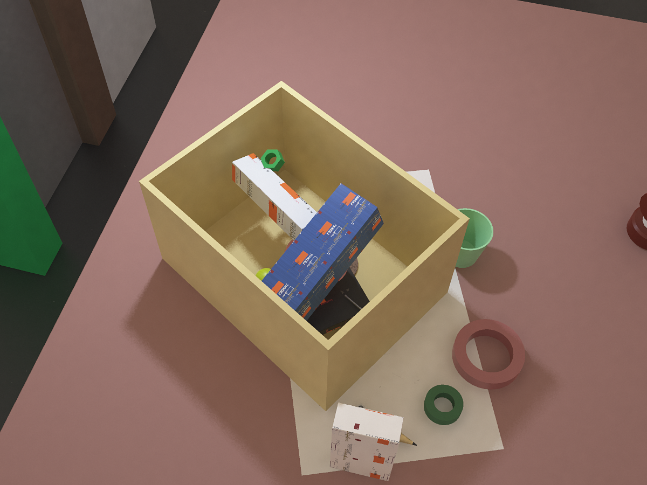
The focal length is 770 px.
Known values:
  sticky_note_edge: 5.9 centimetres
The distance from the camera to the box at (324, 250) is 112.6 centimetres.
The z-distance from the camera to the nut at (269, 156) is 127 centimetres.
